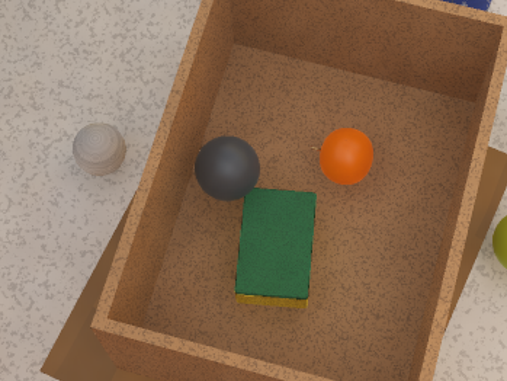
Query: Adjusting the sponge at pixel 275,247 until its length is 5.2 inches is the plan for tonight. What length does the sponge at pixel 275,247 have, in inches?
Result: About 4.7 inches.
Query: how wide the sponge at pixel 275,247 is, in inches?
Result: Approximately 2.9 inches.
